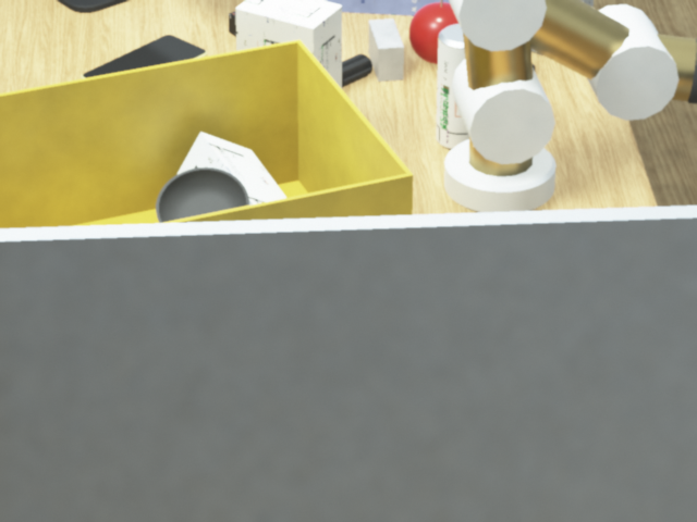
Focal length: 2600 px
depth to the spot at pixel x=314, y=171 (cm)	274
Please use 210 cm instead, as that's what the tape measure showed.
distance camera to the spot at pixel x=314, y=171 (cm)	210
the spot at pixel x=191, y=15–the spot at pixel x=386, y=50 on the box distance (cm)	22
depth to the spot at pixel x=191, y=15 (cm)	240
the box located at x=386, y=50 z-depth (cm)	228
